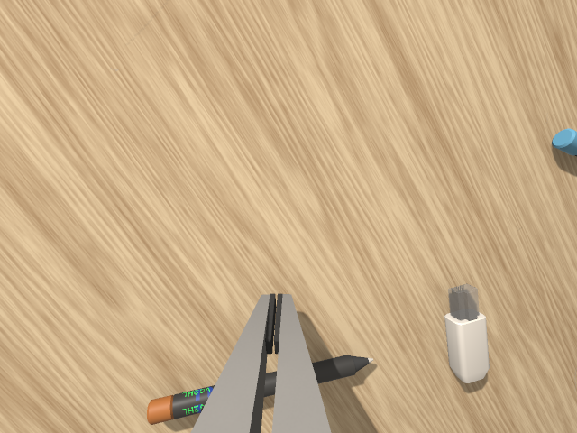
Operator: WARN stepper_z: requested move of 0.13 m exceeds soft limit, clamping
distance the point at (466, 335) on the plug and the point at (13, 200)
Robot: approx 0.206 m
